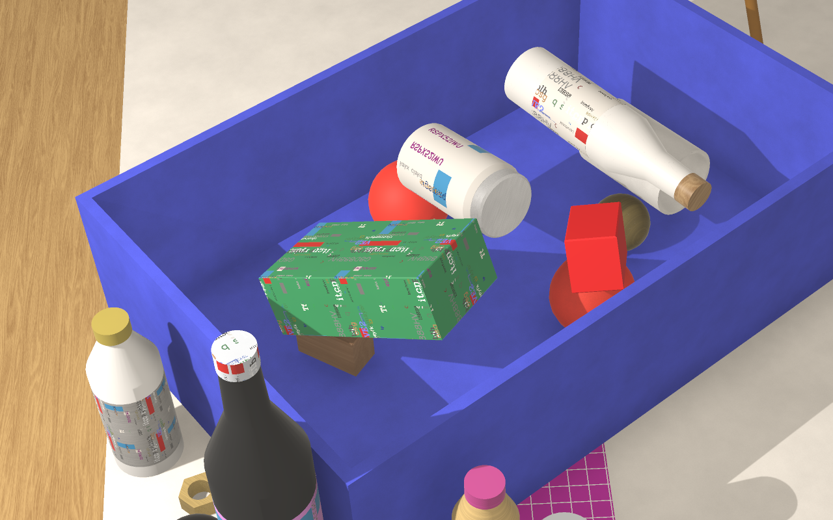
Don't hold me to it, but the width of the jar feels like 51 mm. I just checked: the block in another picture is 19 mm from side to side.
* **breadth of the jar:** 67 mm
